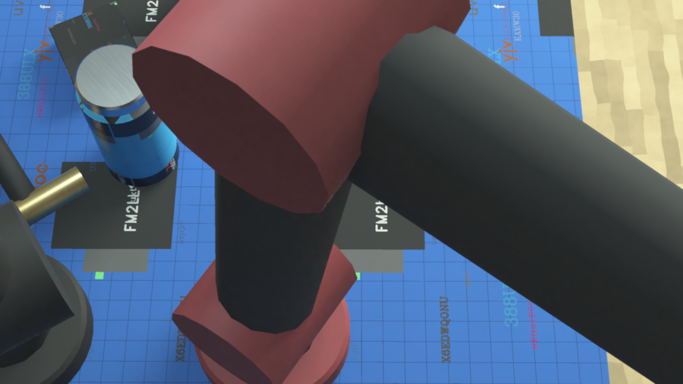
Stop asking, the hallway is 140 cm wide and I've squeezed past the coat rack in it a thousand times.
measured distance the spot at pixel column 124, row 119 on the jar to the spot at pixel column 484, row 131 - 53.3 cm
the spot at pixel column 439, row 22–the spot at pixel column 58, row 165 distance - 66.3 cm
